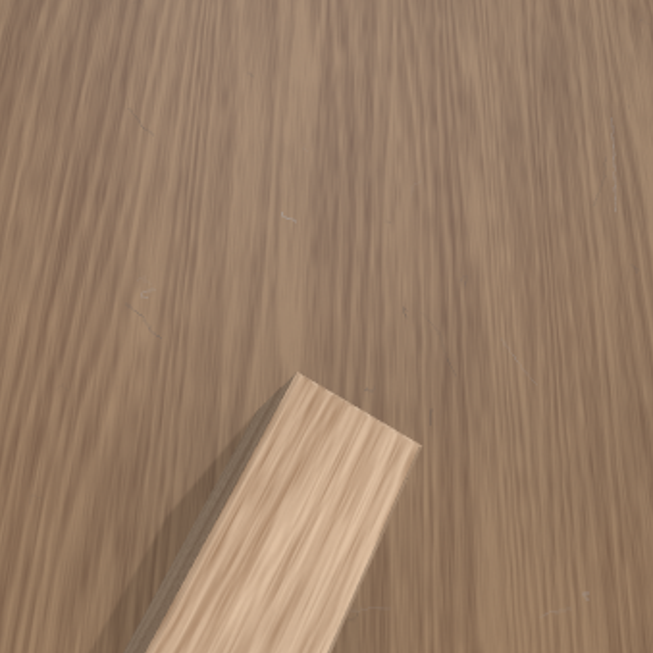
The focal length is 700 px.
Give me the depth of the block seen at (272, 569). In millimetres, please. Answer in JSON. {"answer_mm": 129}
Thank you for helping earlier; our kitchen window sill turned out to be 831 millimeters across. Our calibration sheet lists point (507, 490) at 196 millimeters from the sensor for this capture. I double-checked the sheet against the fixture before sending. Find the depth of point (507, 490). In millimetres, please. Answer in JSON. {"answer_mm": 196}
